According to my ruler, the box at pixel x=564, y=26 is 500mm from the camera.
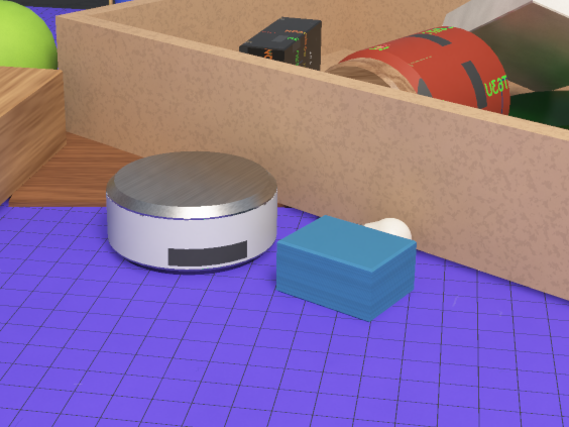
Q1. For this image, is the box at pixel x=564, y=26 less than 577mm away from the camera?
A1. yes

